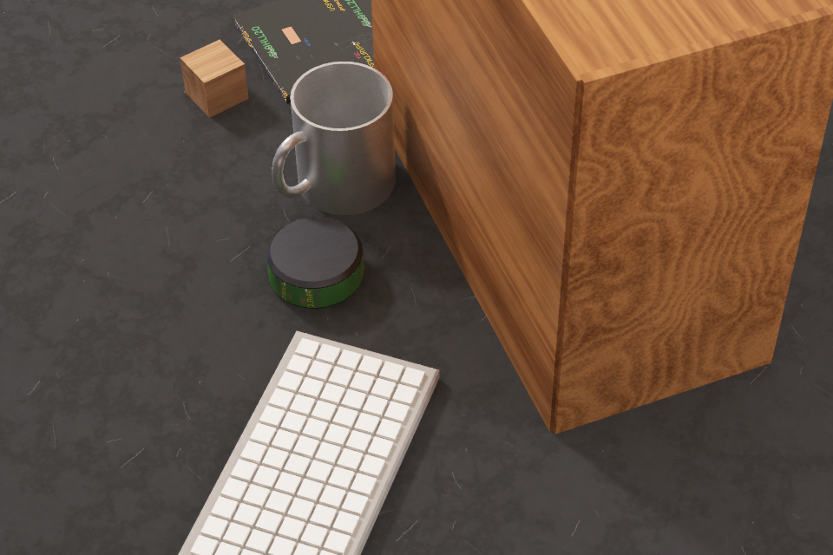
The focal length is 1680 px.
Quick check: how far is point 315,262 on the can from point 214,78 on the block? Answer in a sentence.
That's roughly 25 cm.
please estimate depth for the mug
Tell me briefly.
Roughly 149 cm from the viewpoint.
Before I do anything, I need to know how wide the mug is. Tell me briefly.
About 10 cm.
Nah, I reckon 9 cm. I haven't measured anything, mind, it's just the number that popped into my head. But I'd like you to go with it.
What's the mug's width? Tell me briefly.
Roughly 10 cm.
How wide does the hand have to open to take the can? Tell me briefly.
The can: about 8 cm.
